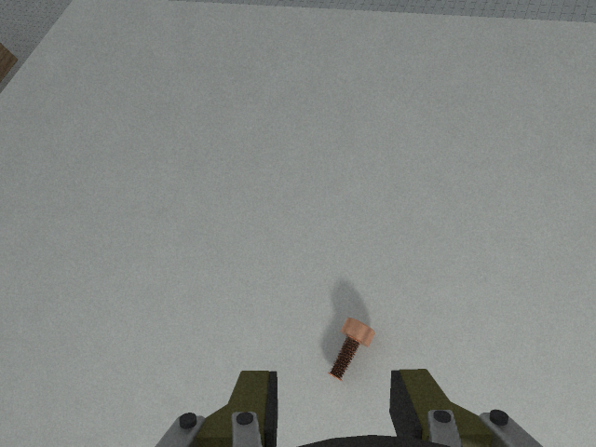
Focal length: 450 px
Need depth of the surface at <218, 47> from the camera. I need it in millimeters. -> 523 millimeters.
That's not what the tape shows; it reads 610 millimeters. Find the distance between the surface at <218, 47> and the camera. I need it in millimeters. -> 610 millimeters.
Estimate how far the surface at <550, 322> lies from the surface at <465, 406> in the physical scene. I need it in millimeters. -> 94 millimeters.
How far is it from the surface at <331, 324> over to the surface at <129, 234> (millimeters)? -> 259 millimeters.
